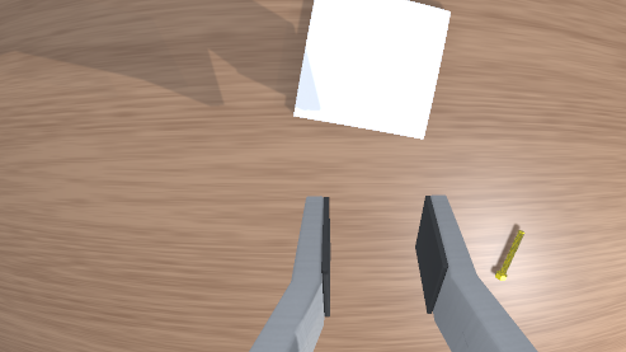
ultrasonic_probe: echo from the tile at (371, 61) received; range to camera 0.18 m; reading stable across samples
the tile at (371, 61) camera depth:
0.18 m.
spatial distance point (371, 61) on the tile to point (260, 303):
0.16 m.
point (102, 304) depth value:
0.24 m.
